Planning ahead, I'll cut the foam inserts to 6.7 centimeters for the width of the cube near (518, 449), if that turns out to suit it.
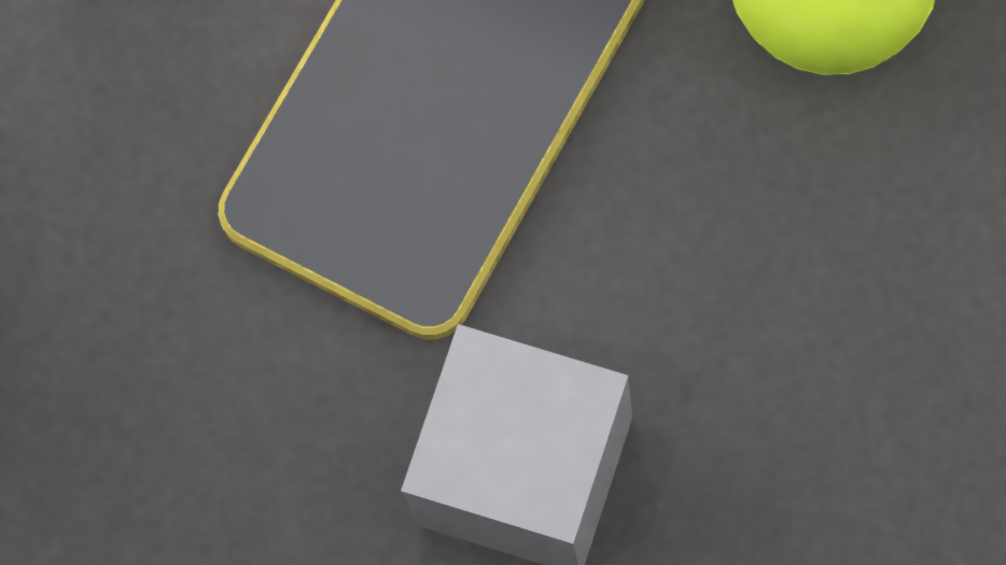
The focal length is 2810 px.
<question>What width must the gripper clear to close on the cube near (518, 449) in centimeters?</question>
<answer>Just about 5.4 centimeters.</answer>
